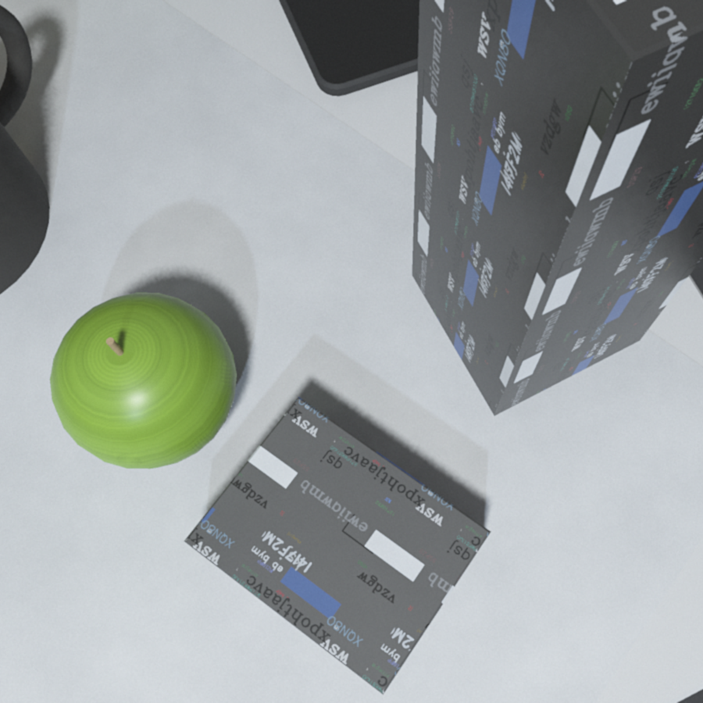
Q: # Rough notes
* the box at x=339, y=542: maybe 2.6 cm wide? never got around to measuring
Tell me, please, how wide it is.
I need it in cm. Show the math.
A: Depth ≈ 28.1 cm
Edges: (244, 464), (436, 613)
Size in pixels = √((436 − 244)² + (613 − 464)²) = 243 px
Focal length ≈ 810 px
True size = depth × size in pixels / focal length = 28.1 × 243 / 810 = 8.4 cm
